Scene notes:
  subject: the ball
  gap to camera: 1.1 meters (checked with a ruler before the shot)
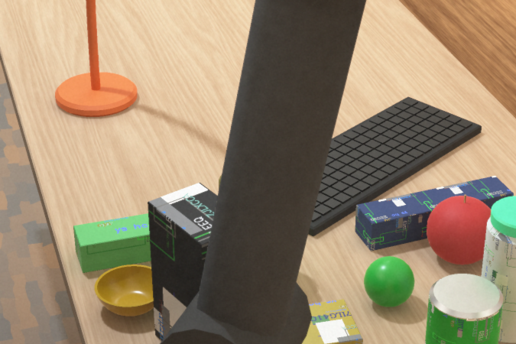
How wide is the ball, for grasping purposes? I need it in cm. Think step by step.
Depth ≈ 110.0 cm, as given
Endpoints: (371, 263), (407, 299)
Apparent size = sqrt((407 - 371)^2 + (299 - 263)^2) = 51 px
Focal length ≈ 1260 px
Physical size = depth * apparent size / focal length = 110.0 * 51 / 1260 = 4.5 cm
